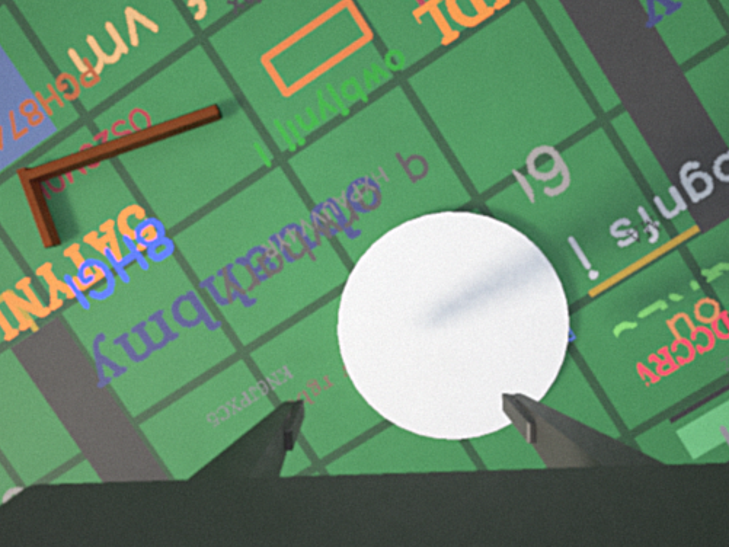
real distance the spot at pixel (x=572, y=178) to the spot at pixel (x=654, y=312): 63 millimeters.
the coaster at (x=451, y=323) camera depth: 183 millimeters.
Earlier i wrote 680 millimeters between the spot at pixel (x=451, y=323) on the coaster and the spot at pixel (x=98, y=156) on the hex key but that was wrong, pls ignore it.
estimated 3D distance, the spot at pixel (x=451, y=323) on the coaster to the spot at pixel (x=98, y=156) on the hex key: 156 millimeters.
